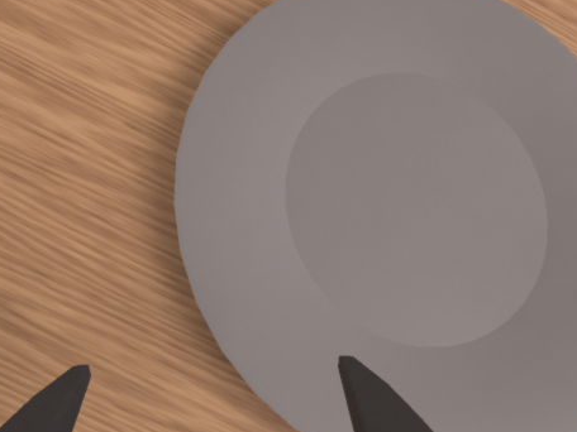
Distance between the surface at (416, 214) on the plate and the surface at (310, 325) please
around 83 millimeters
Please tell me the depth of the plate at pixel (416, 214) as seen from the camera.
around 231 millimeters
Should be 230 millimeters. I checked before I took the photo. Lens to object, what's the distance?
230 millimeters
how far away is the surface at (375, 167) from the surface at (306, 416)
around 126 millimeters
